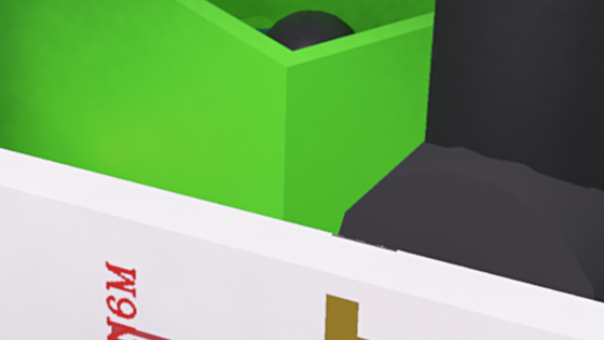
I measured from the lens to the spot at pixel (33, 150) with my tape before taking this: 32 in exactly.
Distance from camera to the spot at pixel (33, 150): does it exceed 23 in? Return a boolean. True
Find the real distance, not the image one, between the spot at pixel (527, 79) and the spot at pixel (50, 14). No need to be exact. 14 in.
